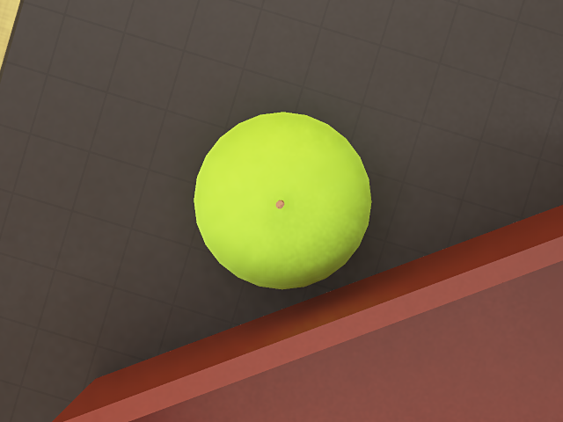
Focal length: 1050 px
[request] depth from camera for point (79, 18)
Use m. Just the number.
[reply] 0.394
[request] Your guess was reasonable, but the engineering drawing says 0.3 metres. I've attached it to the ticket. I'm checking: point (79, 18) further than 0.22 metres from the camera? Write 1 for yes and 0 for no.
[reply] 1
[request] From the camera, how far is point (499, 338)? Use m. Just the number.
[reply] 0.298
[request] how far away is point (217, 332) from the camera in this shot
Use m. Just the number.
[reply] 0.303
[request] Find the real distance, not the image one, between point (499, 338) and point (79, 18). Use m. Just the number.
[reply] 0.15
